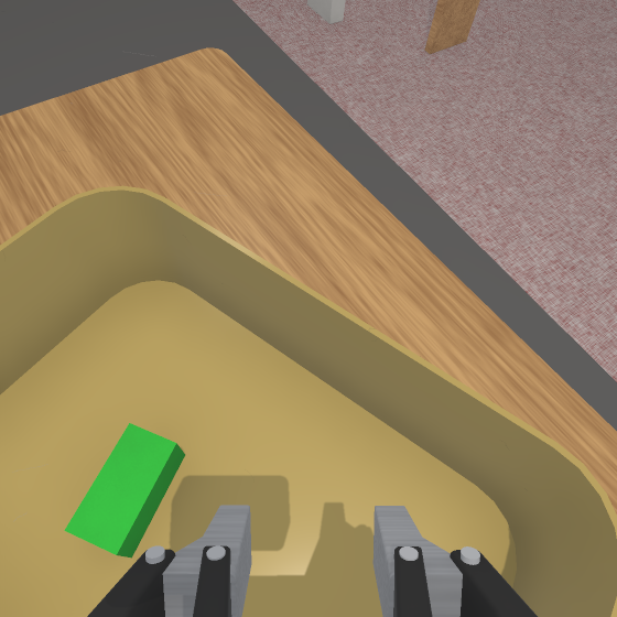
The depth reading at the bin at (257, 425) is 9.8 in.
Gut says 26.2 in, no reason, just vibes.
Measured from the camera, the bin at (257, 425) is 9.8 in away.
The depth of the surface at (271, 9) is 80.2 in.
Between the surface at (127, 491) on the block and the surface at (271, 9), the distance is 90.8 in.
